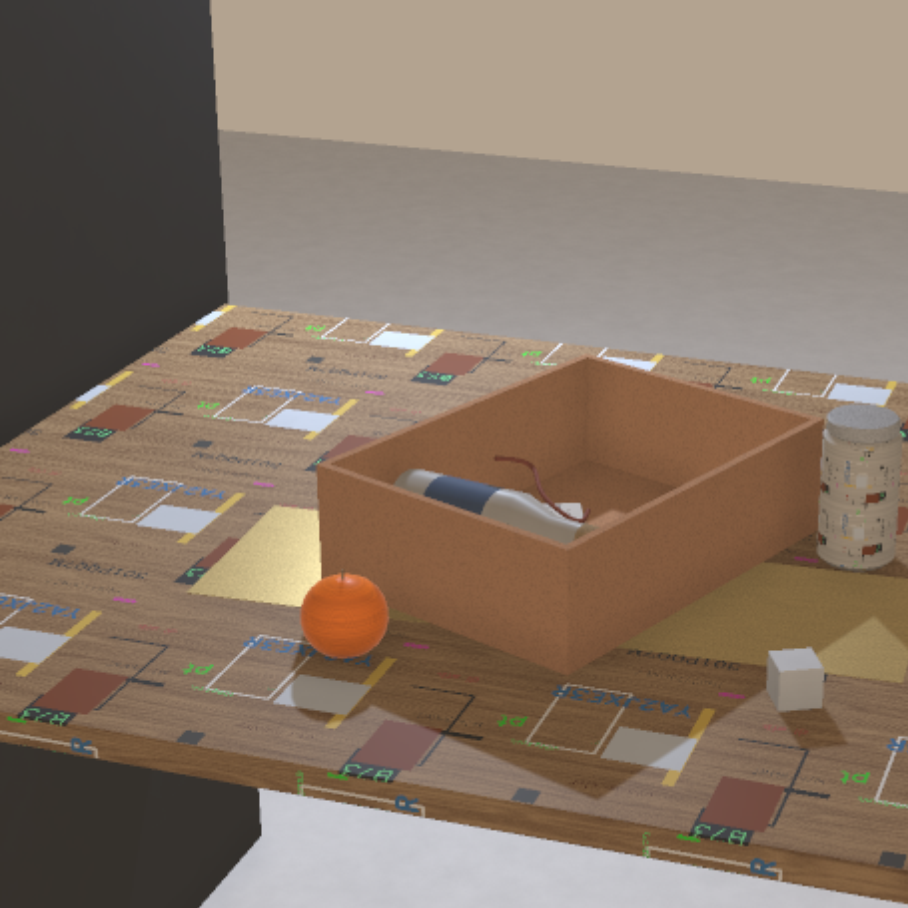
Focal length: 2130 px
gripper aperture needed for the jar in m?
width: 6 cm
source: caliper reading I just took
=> 0.06
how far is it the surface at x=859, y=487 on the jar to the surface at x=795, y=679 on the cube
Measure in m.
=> 0.23
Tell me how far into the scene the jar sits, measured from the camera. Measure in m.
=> 1.64
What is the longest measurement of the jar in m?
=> 0.13
